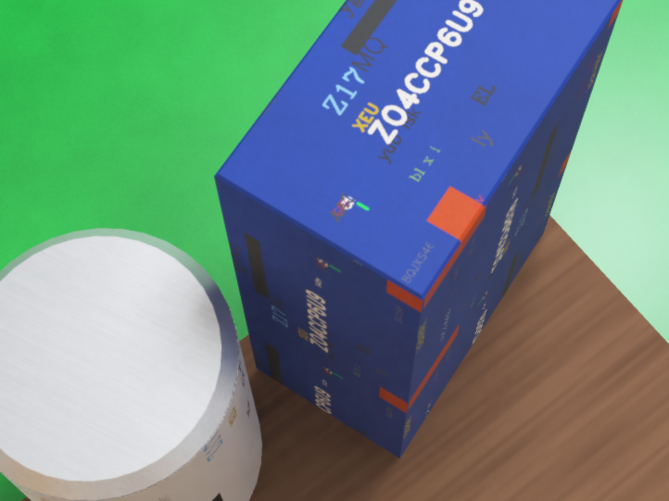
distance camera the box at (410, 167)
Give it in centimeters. 31.6 centimetres
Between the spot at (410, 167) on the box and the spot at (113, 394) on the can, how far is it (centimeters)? 9.7 centimetres
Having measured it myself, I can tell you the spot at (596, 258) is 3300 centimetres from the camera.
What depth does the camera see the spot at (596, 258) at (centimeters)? I think there's been a mix-up: it looks like 47.5 centimetres, not 3300 centimetres.
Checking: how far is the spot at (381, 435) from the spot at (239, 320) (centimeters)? 6.8 centimetres
